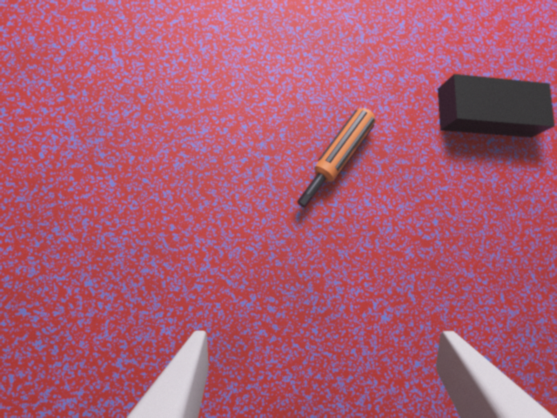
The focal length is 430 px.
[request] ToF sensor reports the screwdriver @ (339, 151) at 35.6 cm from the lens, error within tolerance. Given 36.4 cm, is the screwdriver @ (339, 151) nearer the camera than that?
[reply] Yes.
